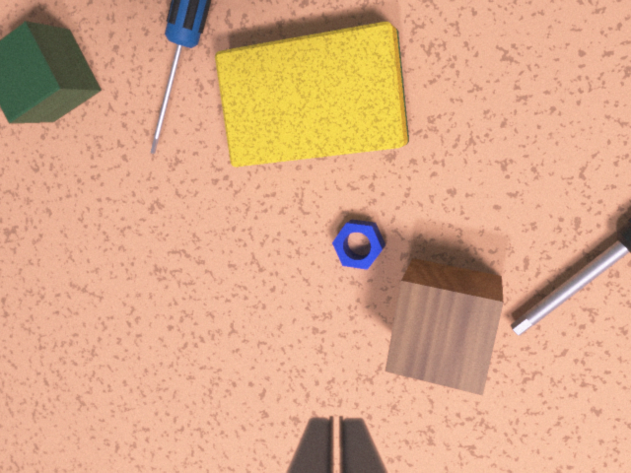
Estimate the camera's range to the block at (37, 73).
36 centimetres.
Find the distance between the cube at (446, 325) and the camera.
31.7 centimetres.
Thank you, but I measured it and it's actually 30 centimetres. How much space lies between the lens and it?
30 centimetres.
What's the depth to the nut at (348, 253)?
34.7 centimetres.
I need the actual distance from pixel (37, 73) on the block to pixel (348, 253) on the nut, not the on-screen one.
19.7 centimetres.
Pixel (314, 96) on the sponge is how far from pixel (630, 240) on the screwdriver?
16.9 centimetres.
